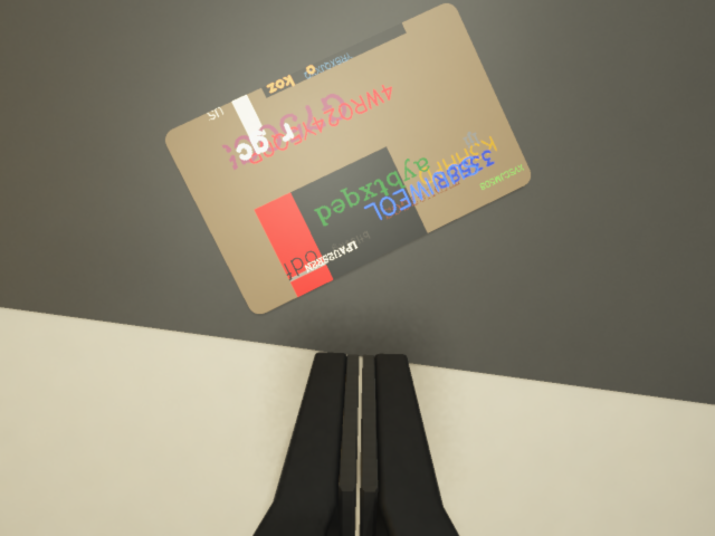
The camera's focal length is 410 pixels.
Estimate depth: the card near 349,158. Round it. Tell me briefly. The camera is 0.11 metres from the card near 349,158.
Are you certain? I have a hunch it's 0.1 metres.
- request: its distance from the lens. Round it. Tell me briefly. Depth: 0.11 metres.
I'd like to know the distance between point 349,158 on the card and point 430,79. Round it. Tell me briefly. They're about 0.03 metres apart.
